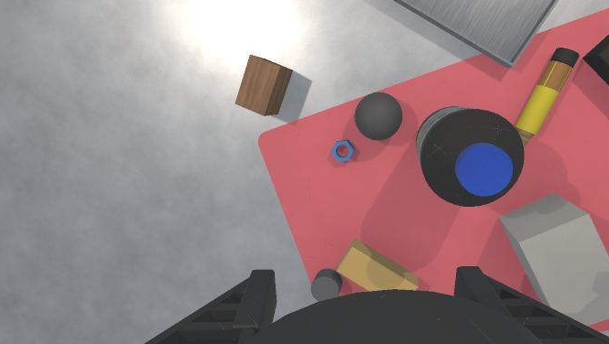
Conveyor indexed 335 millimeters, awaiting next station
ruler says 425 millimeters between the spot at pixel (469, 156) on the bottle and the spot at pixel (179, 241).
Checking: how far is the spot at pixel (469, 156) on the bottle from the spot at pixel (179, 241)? 425 millimeters
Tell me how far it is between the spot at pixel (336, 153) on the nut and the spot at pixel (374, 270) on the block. 150 millimeters
